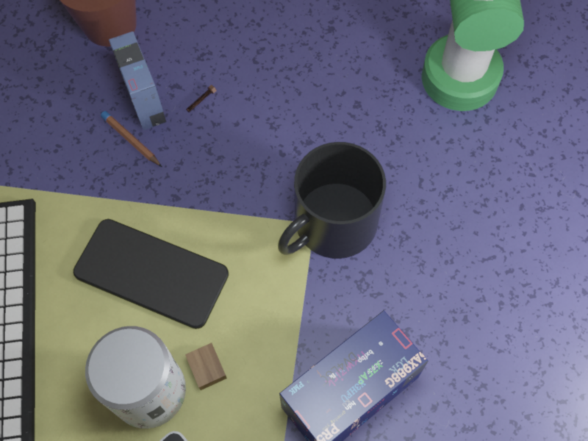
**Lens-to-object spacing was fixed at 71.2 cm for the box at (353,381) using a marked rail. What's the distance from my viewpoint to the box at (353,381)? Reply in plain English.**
The range from the camera to the box at (353,381) is 71.2 cm.

